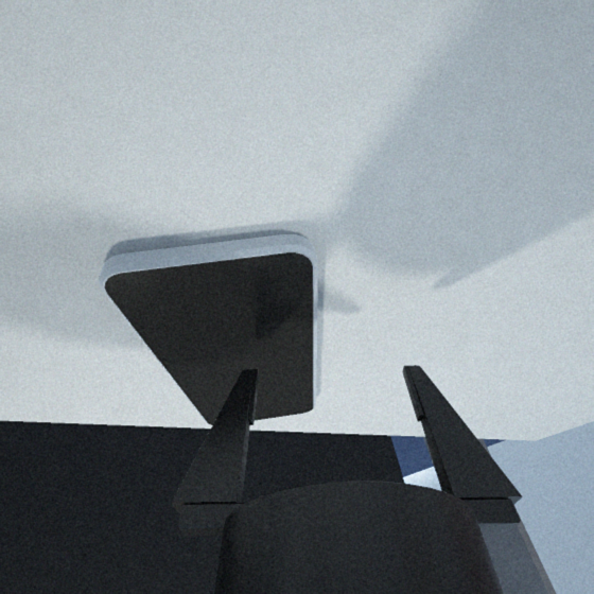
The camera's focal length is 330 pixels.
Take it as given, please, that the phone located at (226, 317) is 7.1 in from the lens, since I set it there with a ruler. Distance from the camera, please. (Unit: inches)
7.1 in.
